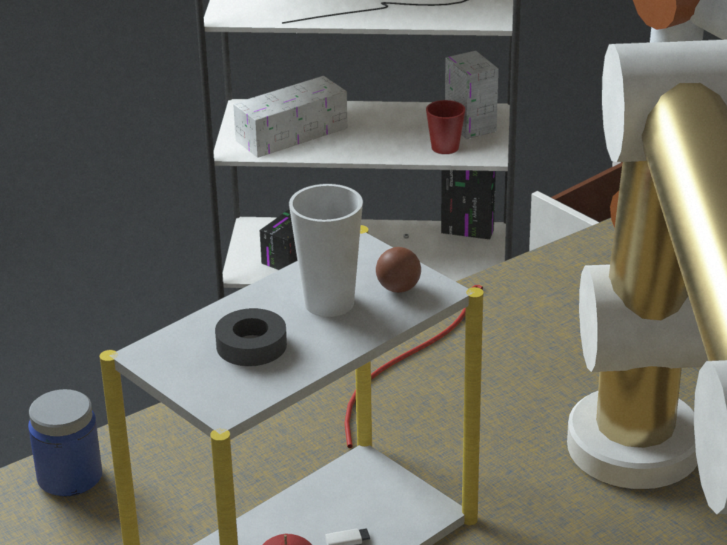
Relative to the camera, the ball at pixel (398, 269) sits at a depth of 5.2 feet.
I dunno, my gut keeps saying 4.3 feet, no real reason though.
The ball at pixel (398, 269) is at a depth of 5.2 feet.
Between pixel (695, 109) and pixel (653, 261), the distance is 0.7 feet.
